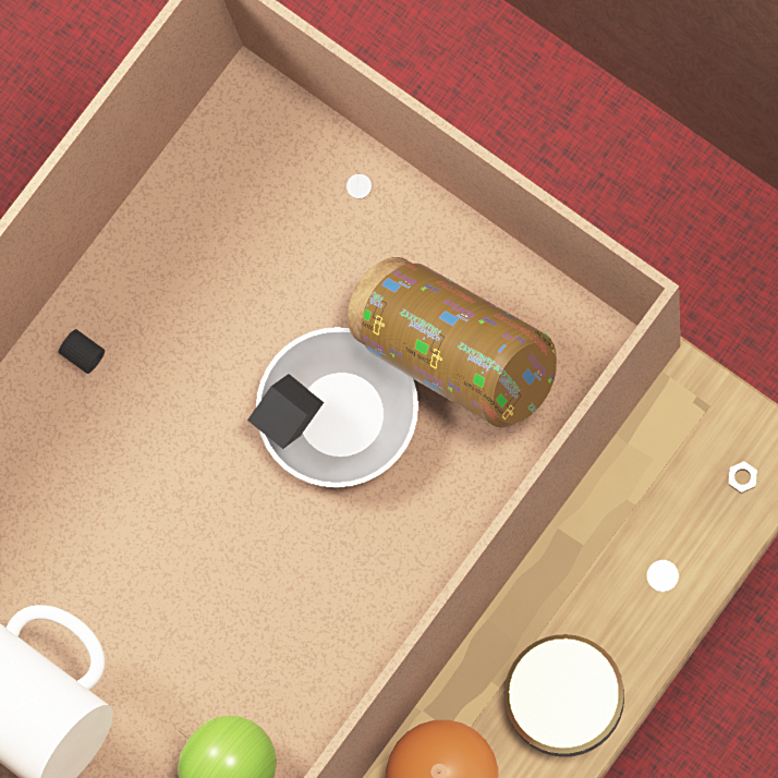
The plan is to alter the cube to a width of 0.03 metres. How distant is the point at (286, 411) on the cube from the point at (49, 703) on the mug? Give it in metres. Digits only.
0.28
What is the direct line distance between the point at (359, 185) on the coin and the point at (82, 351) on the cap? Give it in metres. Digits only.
0.23
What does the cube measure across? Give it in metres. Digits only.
0.04
